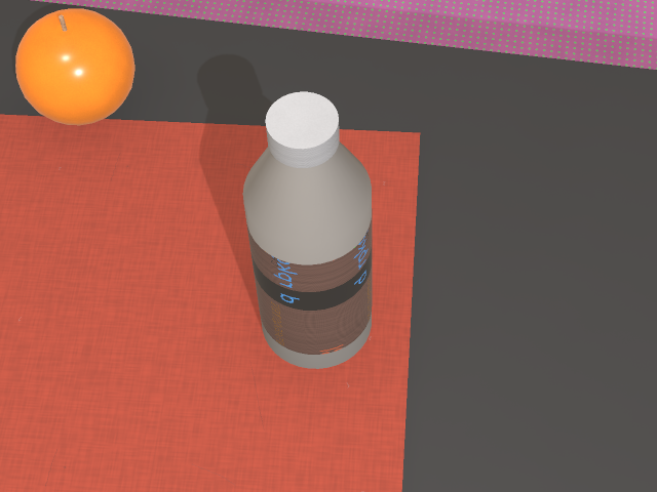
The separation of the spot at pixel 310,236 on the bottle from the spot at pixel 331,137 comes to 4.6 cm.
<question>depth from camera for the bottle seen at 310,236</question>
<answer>50.3 cm from the camera.</answer>
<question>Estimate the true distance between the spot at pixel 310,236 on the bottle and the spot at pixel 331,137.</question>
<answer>No need to estimate: it's 4.6 cm.</answer>
